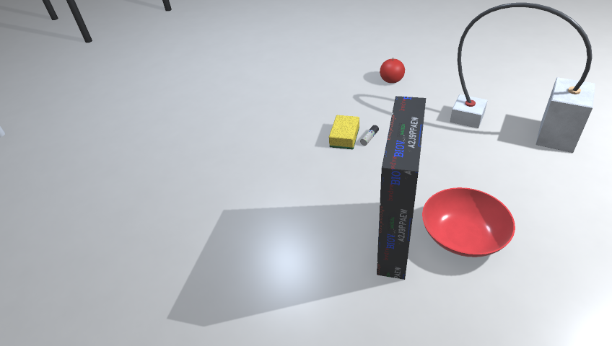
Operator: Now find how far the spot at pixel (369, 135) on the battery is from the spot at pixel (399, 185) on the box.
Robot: 488 millimetres
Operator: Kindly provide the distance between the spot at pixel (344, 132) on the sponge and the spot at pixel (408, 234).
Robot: 450 millimetres
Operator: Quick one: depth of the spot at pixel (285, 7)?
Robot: 1874 millimetres
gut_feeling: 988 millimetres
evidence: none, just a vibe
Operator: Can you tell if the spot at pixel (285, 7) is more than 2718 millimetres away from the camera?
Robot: no
